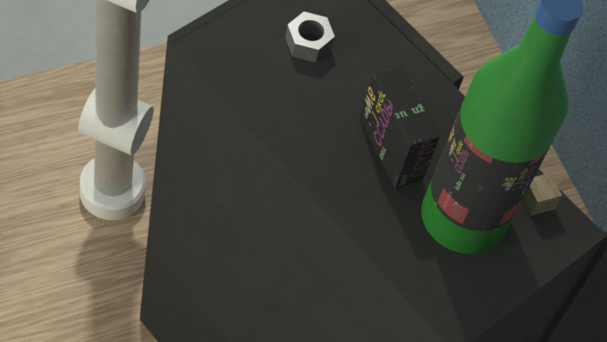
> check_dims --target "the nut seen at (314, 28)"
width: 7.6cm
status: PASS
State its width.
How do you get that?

Actual size = 7.6 cm, as given
No estimate is needed, so the answer is 7.6 cm.
